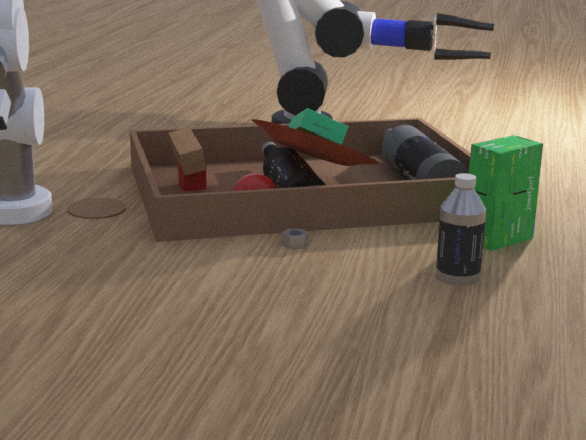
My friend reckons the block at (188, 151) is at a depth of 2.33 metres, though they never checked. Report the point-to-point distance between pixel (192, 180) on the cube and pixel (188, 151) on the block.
about 0.07 metres
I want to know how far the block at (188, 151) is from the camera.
about 1.84 metres
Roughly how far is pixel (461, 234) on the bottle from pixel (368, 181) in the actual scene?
about 0.49 metres
